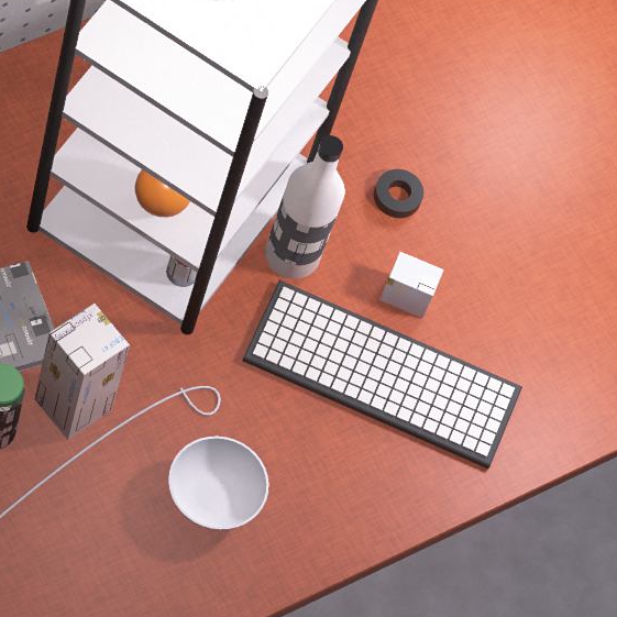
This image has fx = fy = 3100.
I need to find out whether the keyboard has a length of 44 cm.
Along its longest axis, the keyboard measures 36 cm.
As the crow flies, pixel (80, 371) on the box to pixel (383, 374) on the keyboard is 47 cm.
